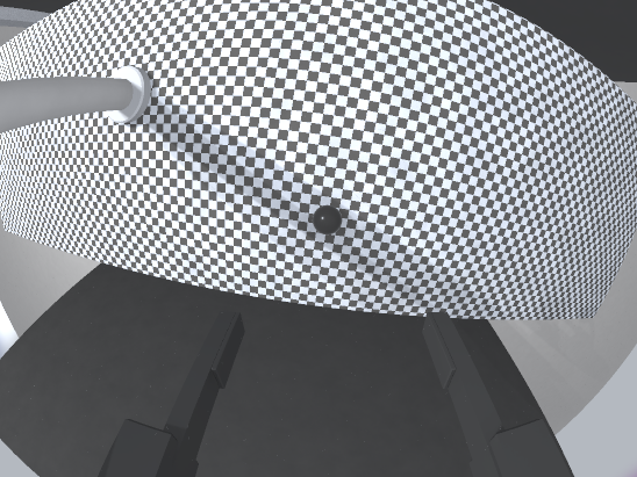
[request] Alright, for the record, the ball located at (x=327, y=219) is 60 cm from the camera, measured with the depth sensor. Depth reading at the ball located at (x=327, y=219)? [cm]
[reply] 60 cm
